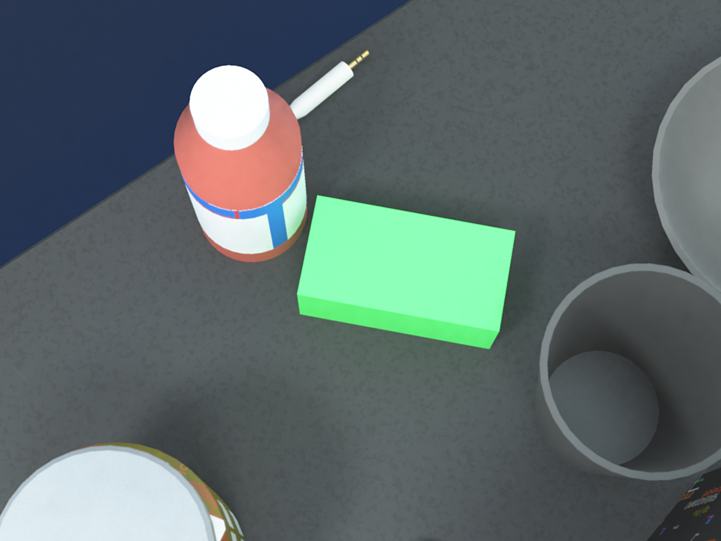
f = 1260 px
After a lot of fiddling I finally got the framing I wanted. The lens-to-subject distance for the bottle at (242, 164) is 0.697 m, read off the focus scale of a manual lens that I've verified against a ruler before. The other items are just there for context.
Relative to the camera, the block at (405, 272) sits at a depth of 0.787 m.
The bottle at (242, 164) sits 0.697 m from the camera.
